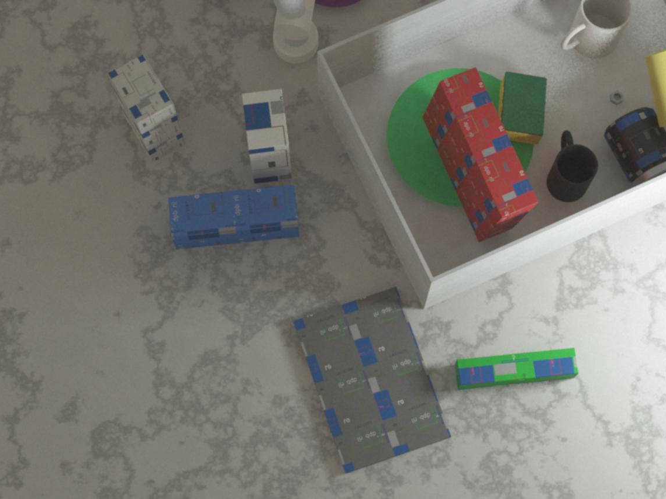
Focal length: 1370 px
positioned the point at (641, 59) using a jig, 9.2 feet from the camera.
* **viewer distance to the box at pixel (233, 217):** 8.6 feet.
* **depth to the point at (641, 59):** 9.2 feet.
